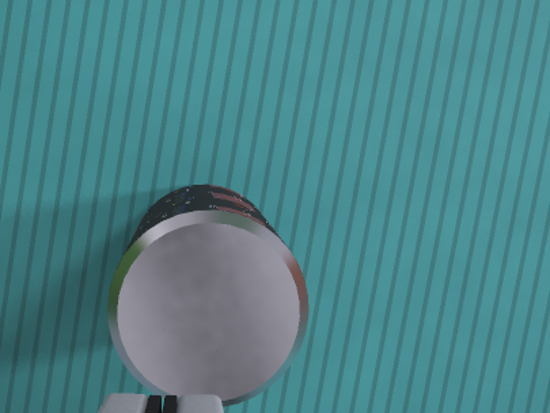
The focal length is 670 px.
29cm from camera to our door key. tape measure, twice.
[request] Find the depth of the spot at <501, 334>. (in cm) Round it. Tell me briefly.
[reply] Looks like 38cm.
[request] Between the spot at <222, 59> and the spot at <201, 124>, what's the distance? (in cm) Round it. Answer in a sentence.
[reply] I'd say 4cm.
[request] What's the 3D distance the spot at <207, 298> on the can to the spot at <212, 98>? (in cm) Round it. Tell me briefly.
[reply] About 13cm.
